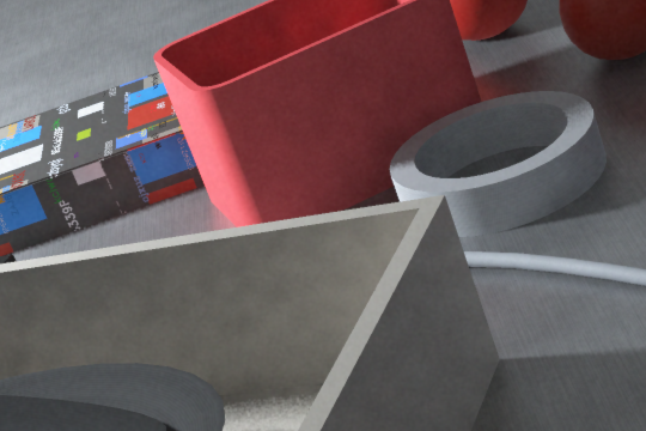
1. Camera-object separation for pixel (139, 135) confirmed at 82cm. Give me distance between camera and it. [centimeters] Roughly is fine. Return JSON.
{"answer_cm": 82}
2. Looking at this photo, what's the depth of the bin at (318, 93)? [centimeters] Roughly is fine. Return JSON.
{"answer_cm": 72}
